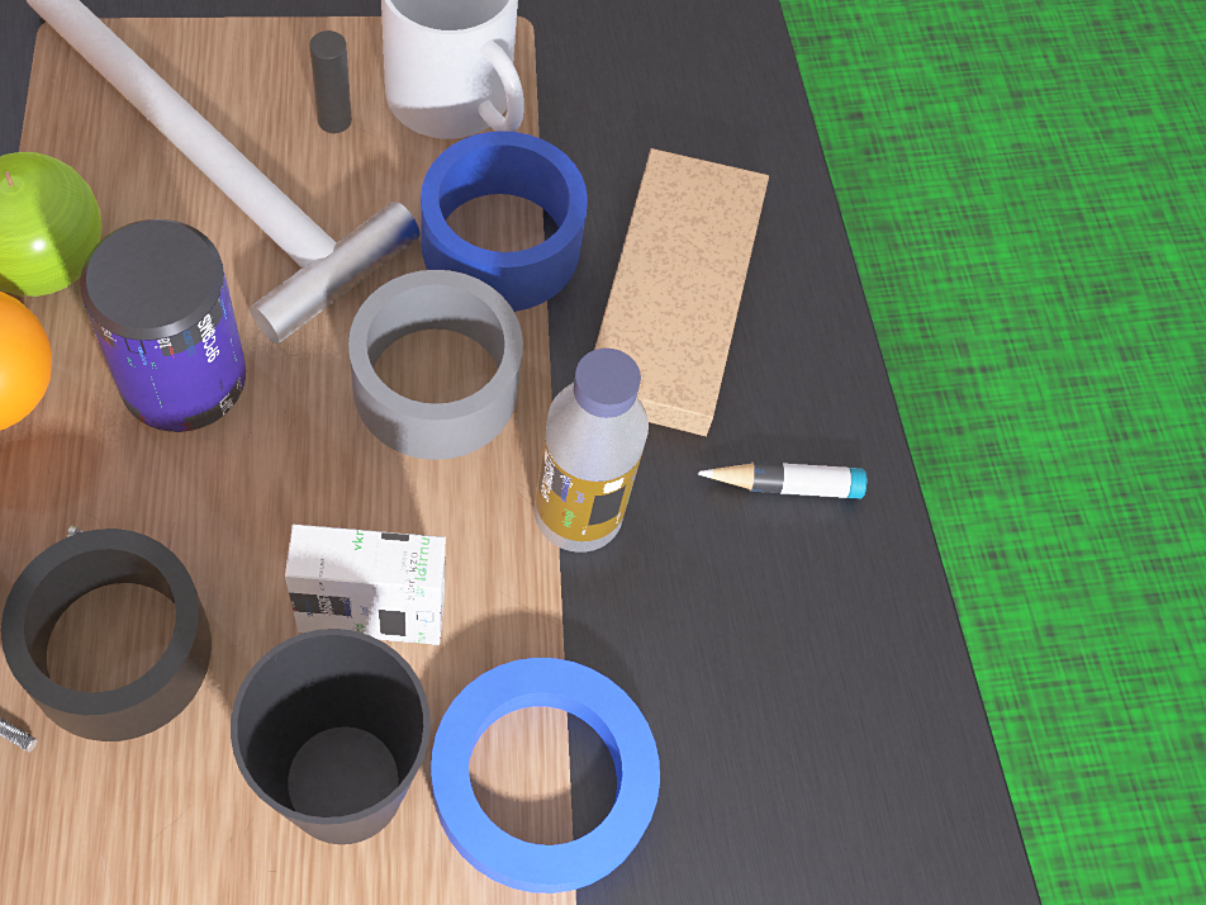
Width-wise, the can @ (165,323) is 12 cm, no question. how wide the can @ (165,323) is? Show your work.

True size = 12.0 cm (given)
So the width is 12.0 cm.
